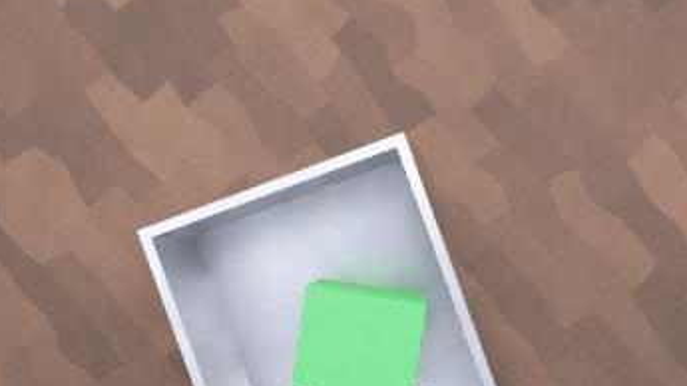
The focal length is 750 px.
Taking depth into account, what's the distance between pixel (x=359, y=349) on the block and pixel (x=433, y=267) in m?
Approximately 0.077 m
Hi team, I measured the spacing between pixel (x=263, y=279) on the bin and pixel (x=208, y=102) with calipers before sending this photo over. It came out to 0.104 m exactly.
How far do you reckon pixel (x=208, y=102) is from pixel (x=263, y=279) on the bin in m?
0.104 m
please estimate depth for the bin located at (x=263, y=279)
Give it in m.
Approximately 0.419 m
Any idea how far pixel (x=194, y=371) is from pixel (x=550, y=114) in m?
Approximately 0.23 m
